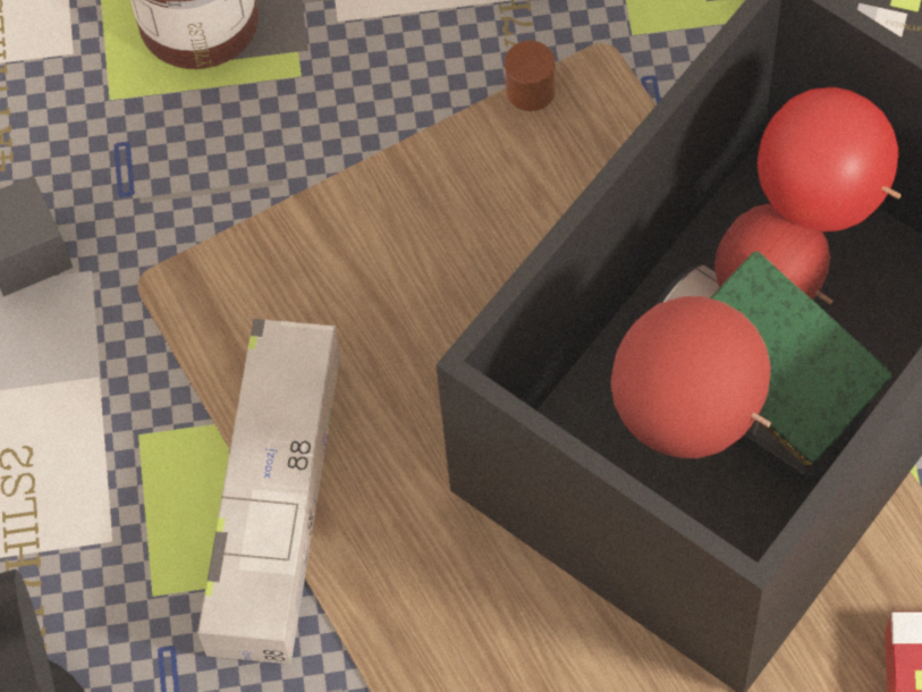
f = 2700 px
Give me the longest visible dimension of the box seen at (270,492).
Approximately 0.6 feet.
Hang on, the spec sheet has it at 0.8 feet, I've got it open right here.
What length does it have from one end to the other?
I'll go with the given 0.8 feet.
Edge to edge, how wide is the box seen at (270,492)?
0.2 feet wide.
